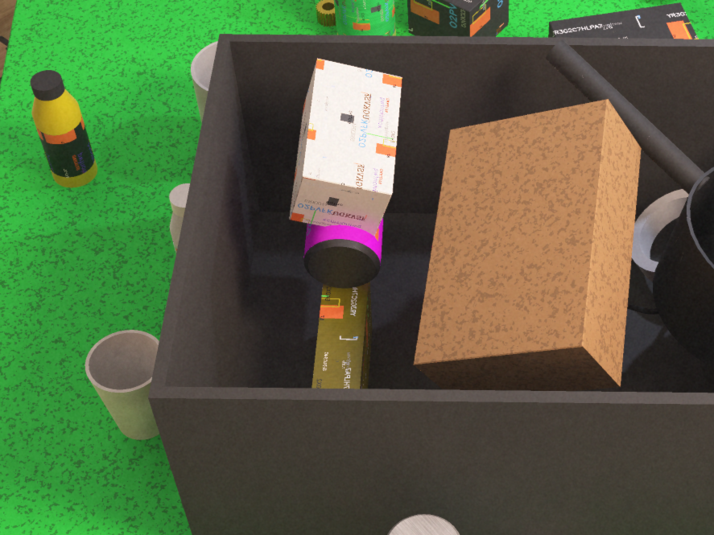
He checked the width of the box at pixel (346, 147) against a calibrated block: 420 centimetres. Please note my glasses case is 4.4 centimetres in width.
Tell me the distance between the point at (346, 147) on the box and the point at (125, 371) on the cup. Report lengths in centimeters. 28.8 centimetres
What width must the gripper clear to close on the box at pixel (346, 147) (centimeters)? It looks closer to 7.9 centimetres, so I'd double-check that 420 centimetres.
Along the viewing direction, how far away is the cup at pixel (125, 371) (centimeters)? 121.9 centimetres
